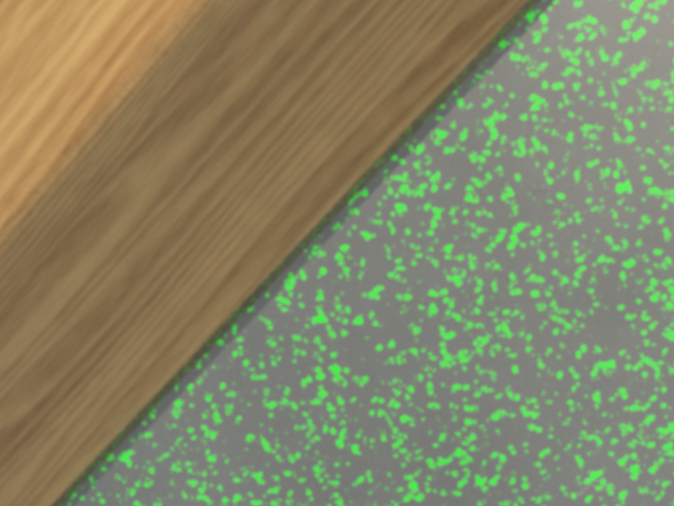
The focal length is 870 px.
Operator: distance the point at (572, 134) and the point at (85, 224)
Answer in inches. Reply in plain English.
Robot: In the real scene, the point at (572, 134) and the point at (85, 224) are separated by 35.4 inches, point to point.
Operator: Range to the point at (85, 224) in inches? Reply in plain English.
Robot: In camera coordinates, the point at (85, 224) has a depth of 39.8 inches.
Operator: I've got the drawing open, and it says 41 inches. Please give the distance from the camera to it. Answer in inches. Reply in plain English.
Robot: Measured from the camera, the point at (85, 224) is 41 inches away.
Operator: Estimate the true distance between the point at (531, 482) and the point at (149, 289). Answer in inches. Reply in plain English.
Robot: The direct distance between the point at (531, 482) and the point at (149, 289) works out to 35.2 inches.
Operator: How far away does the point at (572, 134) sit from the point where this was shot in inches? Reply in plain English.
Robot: The depth of the point at (572, 134) is 7.2 inches.
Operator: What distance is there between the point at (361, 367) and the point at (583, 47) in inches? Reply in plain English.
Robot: Measured point to point, the point at (361, 367) and the point at (583, 47) are 3.3 inches apart.
